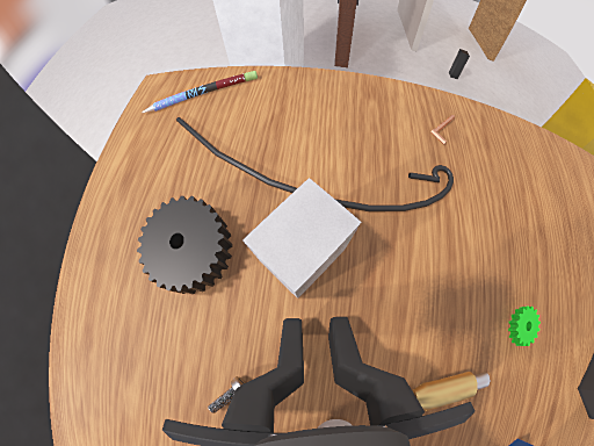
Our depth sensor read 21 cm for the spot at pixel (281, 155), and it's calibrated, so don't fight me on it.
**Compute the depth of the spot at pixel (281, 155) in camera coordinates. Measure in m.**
0.21 m.

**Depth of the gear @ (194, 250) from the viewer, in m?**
Approximately 0.16 m.

